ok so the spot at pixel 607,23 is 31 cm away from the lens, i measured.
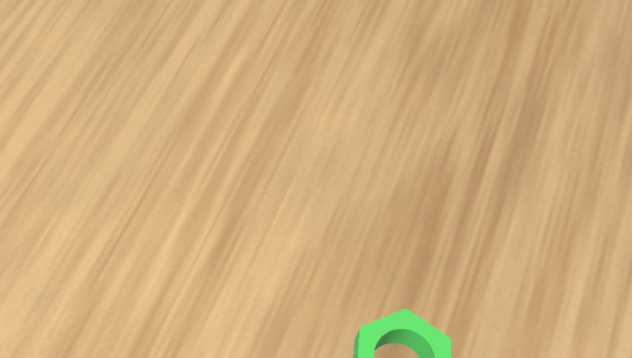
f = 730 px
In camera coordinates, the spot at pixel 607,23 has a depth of 31 cm.
